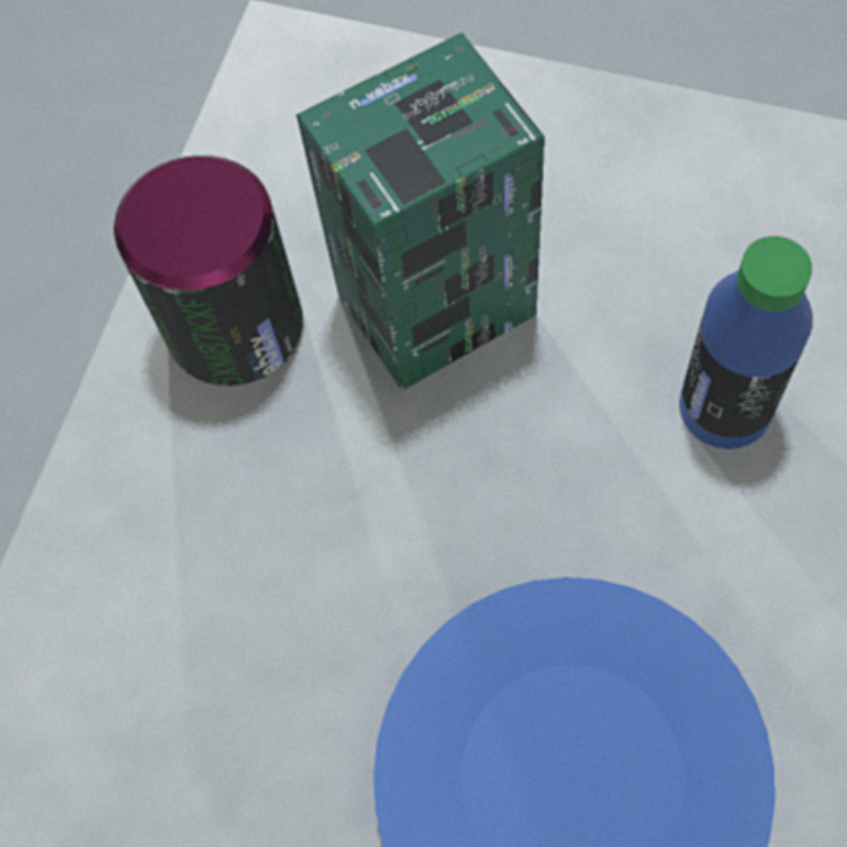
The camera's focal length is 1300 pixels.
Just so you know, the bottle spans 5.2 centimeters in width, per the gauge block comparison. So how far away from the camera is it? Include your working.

Real size ≈ 5.2 cm (from the question)
Edges: (701, 321), (798, 362)
Size in pixels = √((798 - 701)² + (362 - 321)²) = 105 px
Distance = focal length · real size / size in pixels = 1300 · 5.2 / 105 = 64.4 cm
